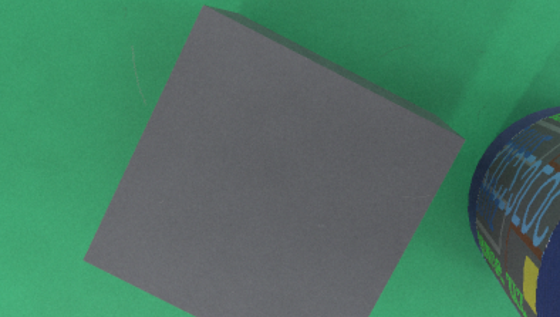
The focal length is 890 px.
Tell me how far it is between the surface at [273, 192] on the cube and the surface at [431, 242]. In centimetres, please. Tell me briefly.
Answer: About 7.2cm.
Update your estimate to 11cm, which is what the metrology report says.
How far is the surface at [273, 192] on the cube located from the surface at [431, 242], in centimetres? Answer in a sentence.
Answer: It comes to 11cm.
